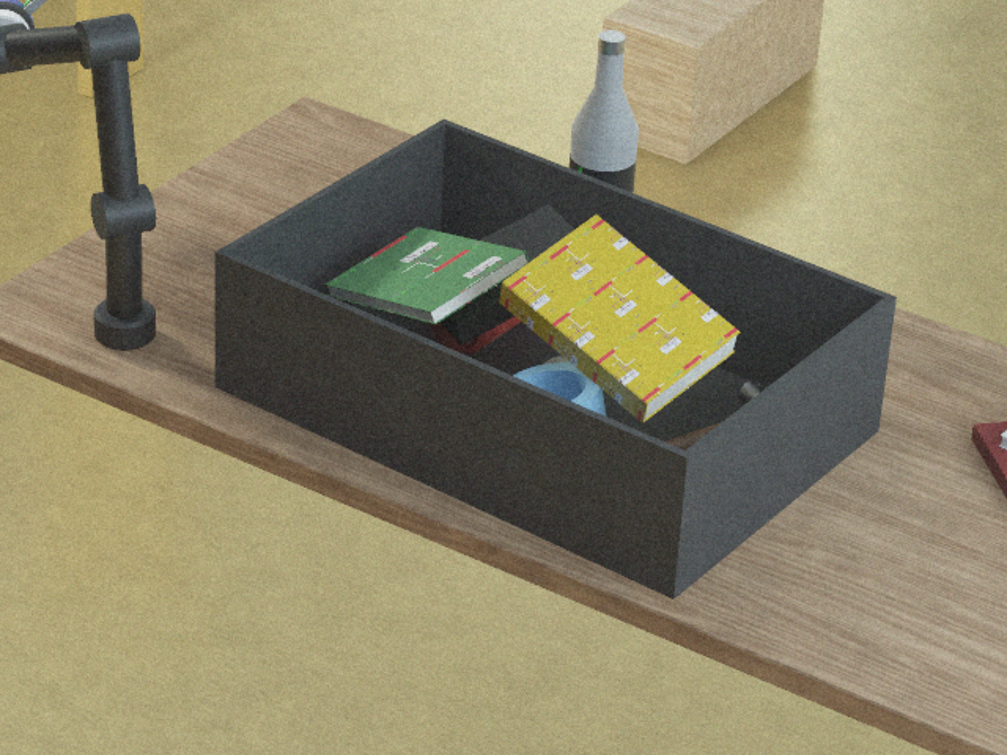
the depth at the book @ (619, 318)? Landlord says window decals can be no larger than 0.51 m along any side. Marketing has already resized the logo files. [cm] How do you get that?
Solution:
Physical size ≈ 21.2 cm
Opposite edges: (543, 253), (696, 382)
Size in pixels = √((696 − 543)² + (382 − 253)²) = 200 px
Focal length ≈ 3240 px
Distance = focal length × physical size ÷ size in pixels = 3240 × 21.2 ÷ 200 = 343.4 cm
